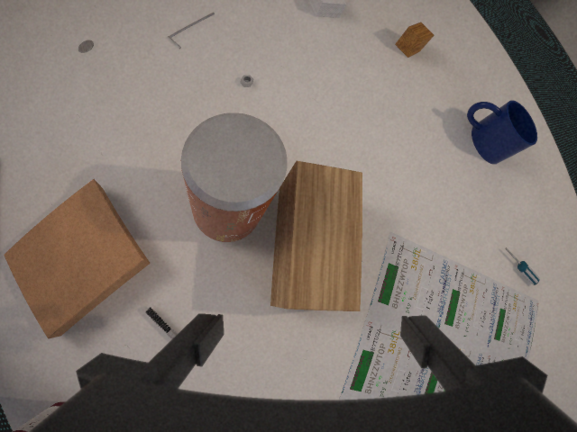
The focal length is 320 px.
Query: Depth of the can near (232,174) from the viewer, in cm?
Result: roughly 18.4 centimetres
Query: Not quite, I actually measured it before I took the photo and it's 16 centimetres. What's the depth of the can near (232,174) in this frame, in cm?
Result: 16 centimetres
